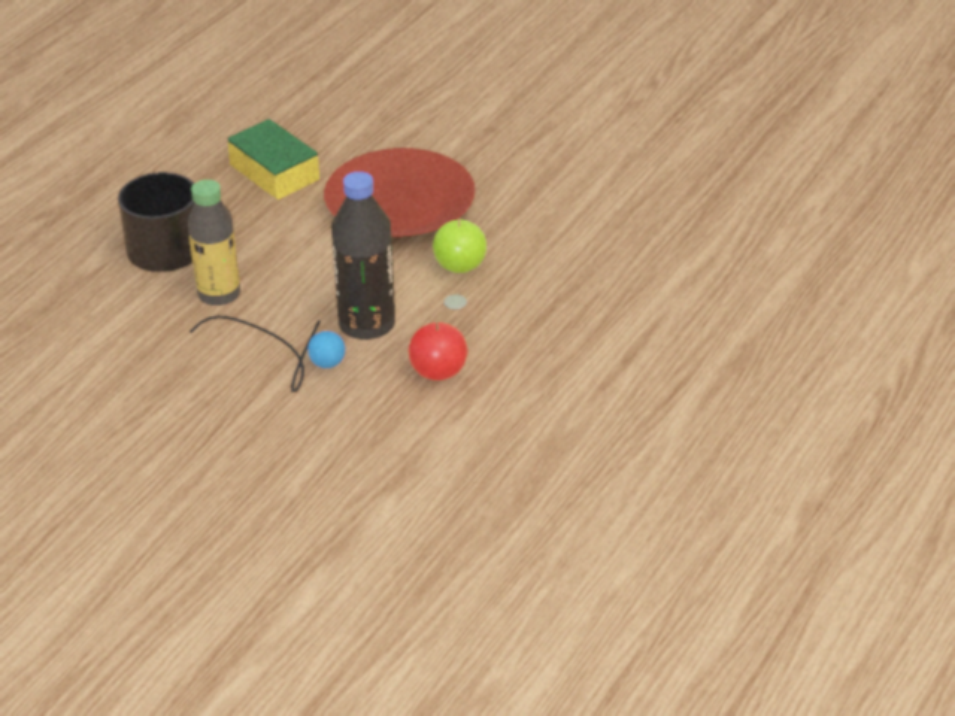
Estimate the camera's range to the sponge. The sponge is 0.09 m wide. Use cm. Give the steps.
Real size = 9.0 cm (from the question)
Opposite edges: (256, 182), (290, 133)
Apparent size = sqrt((290 - 256)^2 + (182 - 133)^2) = 60 px
Focal length: about 1950 px
Distance from the camera = focal length * real size / apparent size = 1950 * 9.0 / 60 = 292.5 cm
